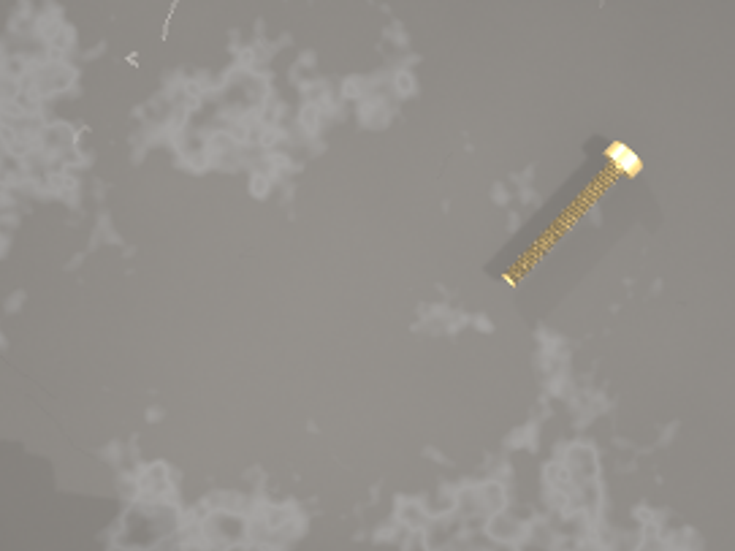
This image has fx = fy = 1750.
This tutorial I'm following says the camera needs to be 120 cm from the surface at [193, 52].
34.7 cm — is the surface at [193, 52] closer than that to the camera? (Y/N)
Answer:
Y
